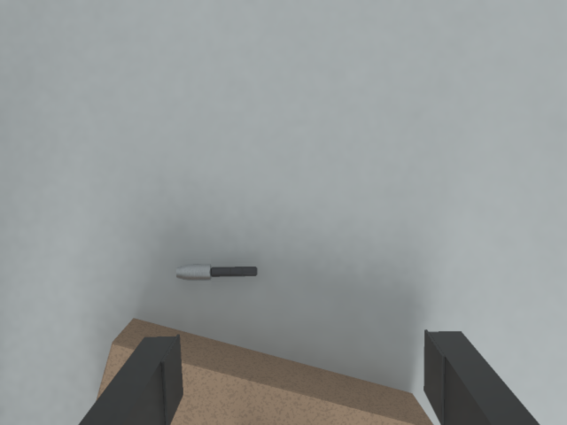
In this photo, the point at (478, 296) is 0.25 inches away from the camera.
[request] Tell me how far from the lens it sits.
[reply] I think there's been a mix-up: it looks like 13.6 inches, not 0.25 inches.
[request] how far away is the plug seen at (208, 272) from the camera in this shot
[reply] Approx. 12.8 inches
